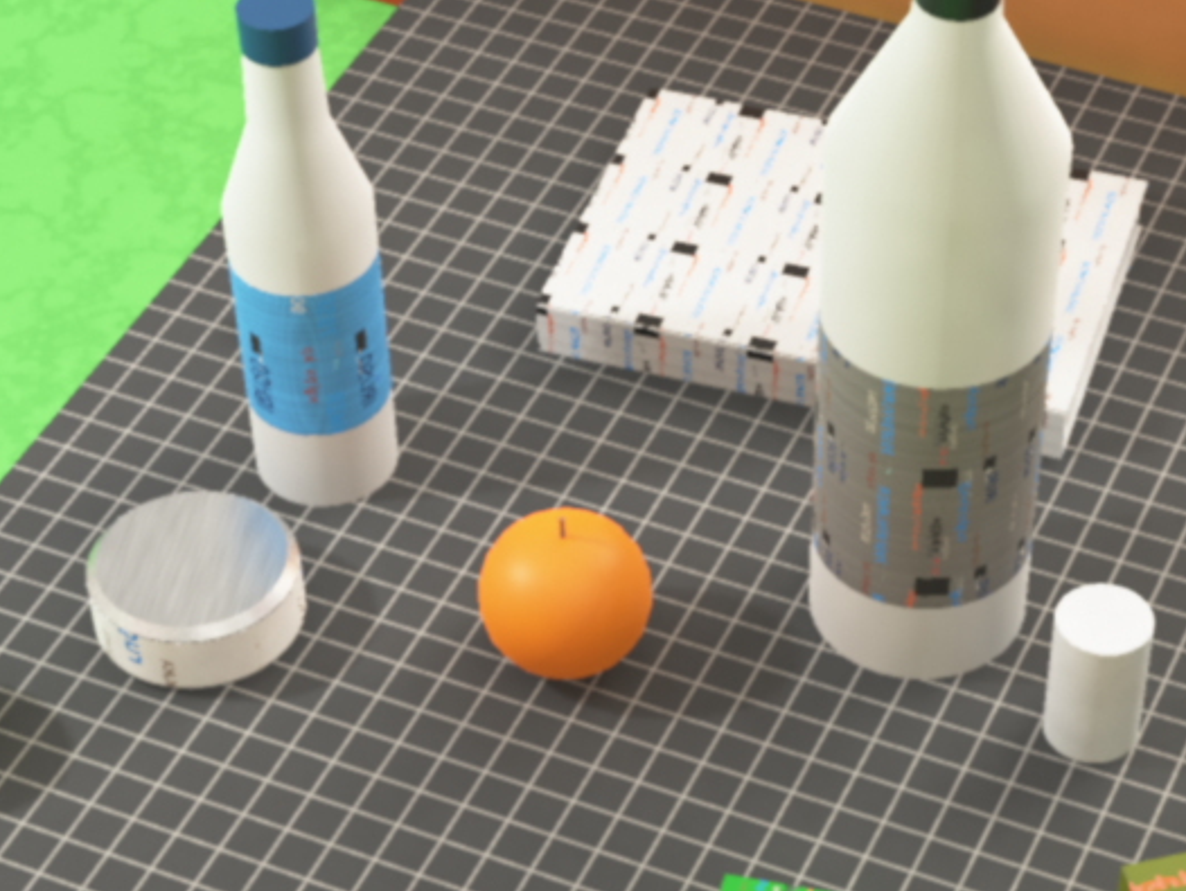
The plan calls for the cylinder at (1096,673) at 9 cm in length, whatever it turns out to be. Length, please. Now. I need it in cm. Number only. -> 7
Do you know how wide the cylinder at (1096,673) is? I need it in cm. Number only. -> 4
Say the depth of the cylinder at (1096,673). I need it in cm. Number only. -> 124
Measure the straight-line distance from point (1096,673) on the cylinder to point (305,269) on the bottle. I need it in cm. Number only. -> 35
